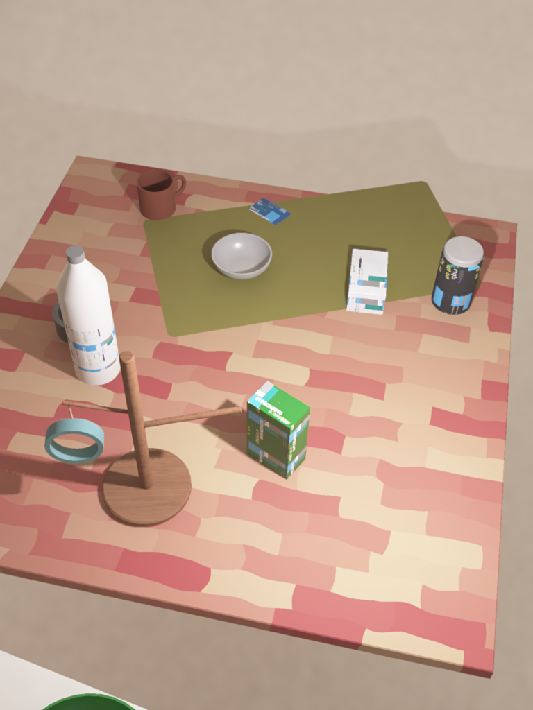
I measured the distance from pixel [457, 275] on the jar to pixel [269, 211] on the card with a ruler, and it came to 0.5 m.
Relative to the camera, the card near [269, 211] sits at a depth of 2.05 m.
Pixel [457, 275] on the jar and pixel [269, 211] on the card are 0.5 m apart.
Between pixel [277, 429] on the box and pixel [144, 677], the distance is 1.06 m.
